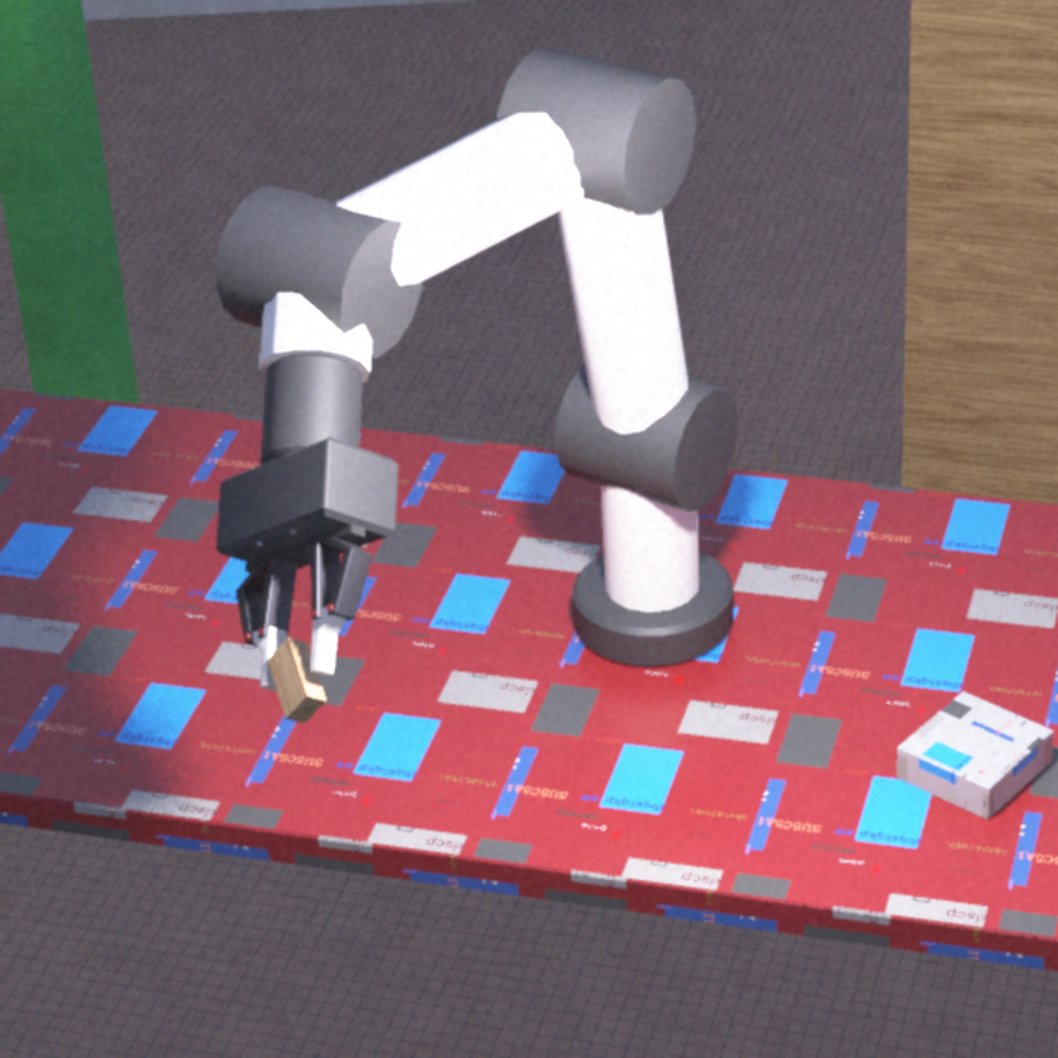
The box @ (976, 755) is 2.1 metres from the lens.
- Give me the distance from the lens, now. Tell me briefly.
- 2.1 metres, as you mentioned.
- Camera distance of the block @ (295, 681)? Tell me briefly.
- 1.86 metres.
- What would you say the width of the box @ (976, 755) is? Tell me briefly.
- 0.08 metres
